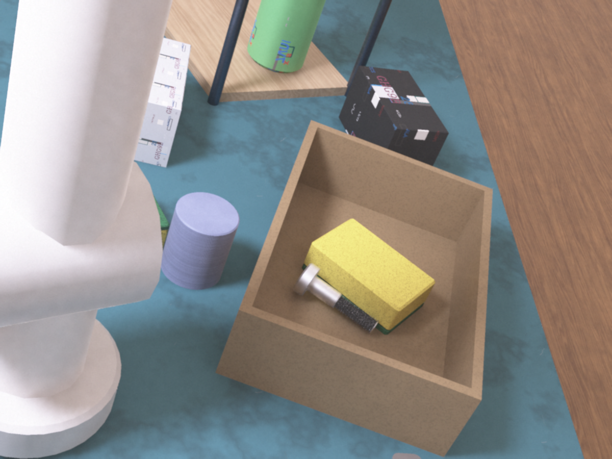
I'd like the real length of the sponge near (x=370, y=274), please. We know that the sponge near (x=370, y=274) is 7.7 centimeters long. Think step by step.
True span = 7.7 cm (as stated)
No estimate is needed, so the answer is 7.7 cm.
